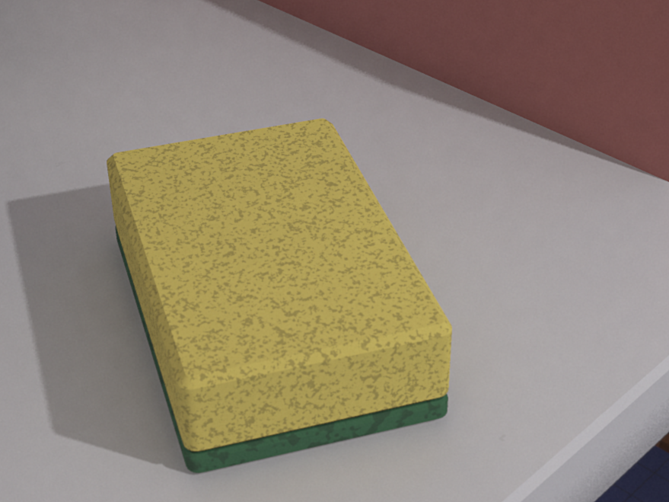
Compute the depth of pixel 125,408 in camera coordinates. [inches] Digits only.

12.7

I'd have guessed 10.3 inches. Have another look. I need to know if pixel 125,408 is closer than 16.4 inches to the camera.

Yes

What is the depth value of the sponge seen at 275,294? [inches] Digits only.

12.2

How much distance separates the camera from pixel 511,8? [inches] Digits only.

16.2

